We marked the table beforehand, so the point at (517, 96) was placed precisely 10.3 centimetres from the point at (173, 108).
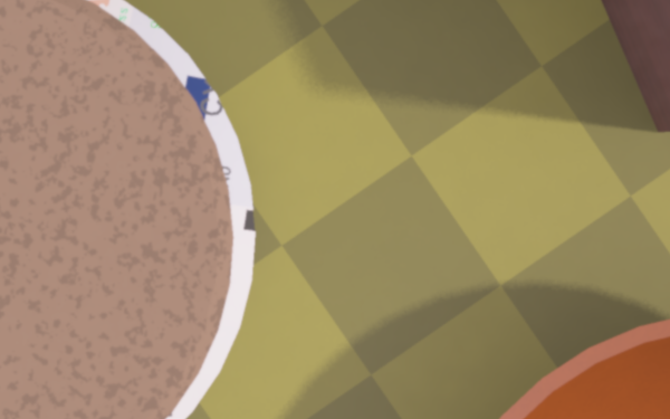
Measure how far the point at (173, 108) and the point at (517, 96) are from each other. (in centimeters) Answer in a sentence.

You said it's 10.3 centimetres.

